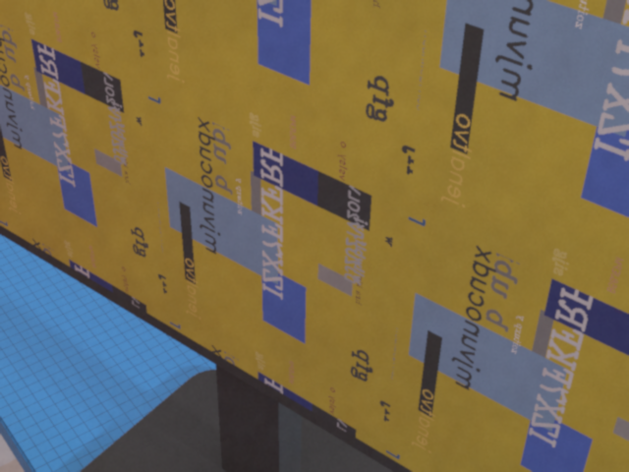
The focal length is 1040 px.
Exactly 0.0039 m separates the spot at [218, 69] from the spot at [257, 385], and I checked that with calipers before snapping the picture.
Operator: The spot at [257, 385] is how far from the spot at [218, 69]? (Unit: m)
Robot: It looks closer to 0.225 m, so I'd double-check that 0.0039 m.
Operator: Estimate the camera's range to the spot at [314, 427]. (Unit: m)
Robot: about 0.807 m
